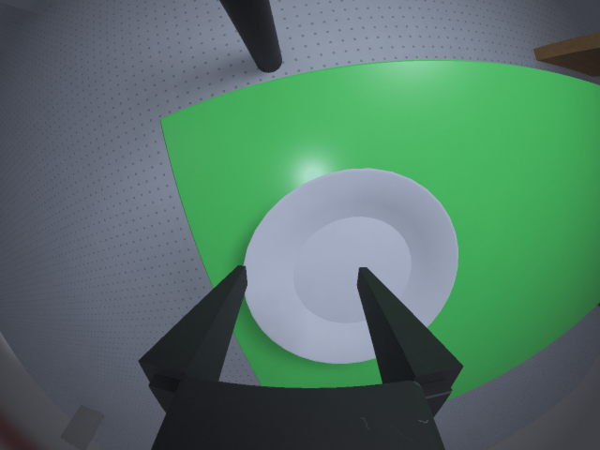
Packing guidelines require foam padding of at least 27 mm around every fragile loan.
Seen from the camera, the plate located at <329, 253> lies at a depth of 236 mm.
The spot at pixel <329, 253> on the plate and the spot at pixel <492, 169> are 204 mm apart.
